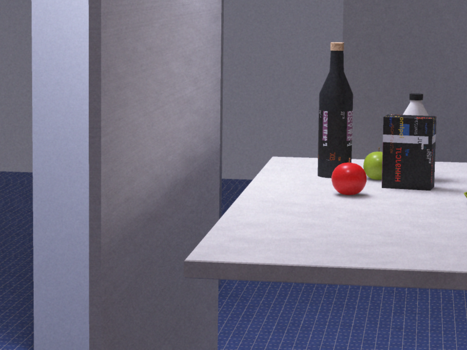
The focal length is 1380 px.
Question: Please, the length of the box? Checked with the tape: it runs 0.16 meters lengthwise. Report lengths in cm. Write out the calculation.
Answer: True size ≈ 16.0 cm (given)
Answer: 16.0 cm
